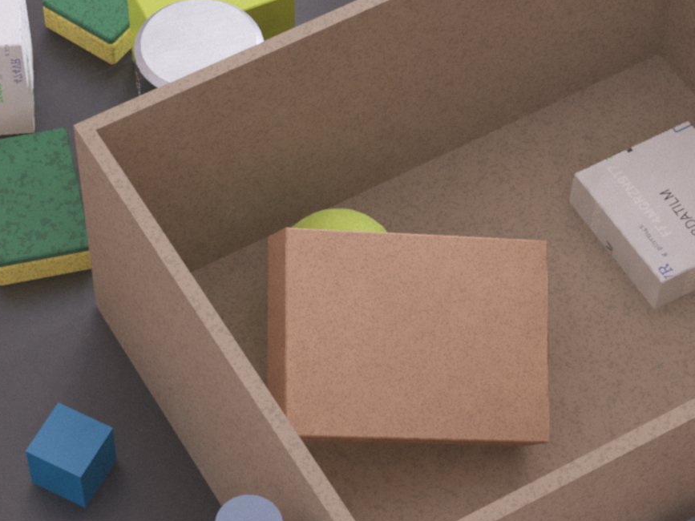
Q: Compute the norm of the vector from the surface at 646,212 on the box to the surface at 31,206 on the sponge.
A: 0.358 m.
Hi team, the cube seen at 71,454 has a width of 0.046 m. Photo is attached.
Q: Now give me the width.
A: 0.046 m.
